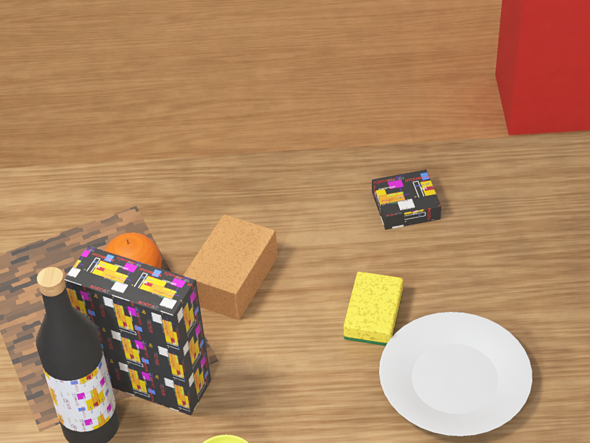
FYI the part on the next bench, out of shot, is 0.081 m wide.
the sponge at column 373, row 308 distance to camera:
1.8 m
